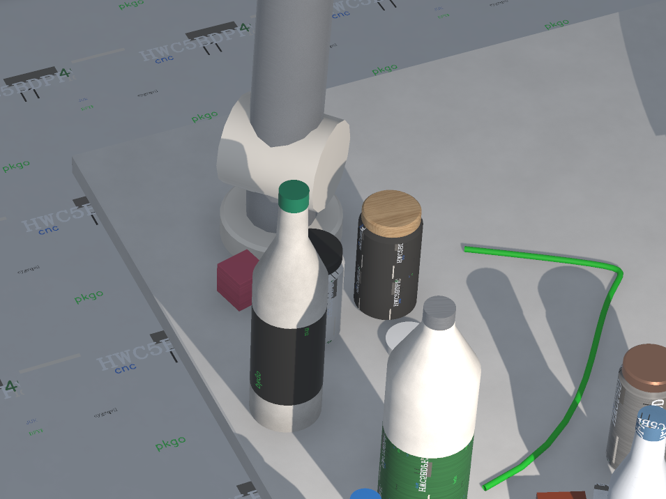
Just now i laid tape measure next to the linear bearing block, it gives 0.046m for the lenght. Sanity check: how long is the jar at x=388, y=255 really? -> 0.15m.
